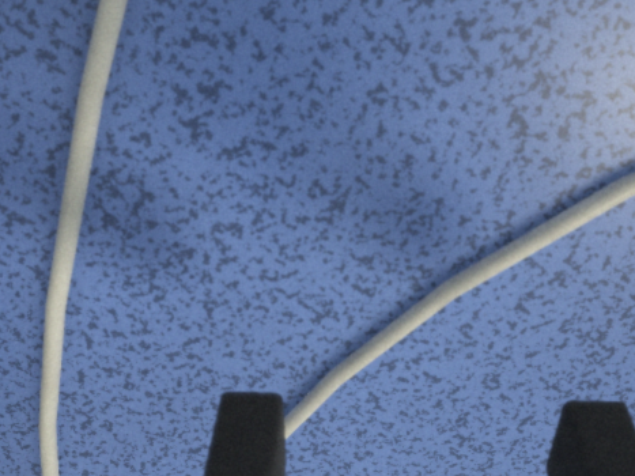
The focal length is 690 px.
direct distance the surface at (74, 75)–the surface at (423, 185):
5.6 cm
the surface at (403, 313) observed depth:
12.6 cm
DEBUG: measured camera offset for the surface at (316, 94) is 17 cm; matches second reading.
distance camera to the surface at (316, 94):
17 cm
